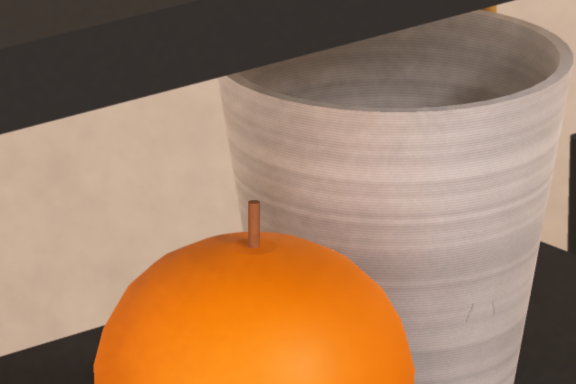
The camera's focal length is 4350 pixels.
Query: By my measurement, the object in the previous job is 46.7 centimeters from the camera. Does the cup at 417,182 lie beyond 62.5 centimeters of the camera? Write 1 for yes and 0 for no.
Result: 1
